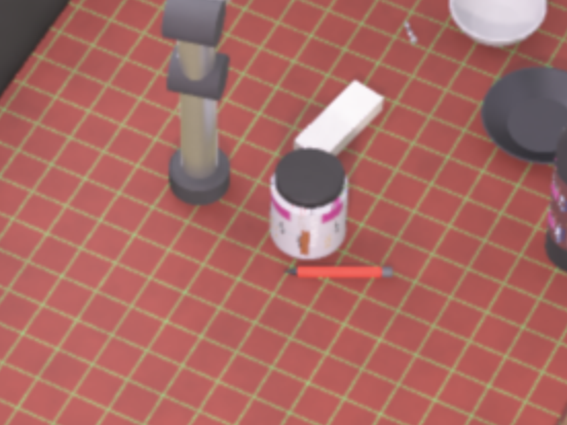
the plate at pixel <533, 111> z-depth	13 ft.
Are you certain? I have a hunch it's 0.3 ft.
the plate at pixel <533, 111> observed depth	13 ft.
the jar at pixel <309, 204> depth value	12.3 ft.
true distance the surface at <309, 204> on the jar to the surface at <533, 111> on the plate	1.1 ft.
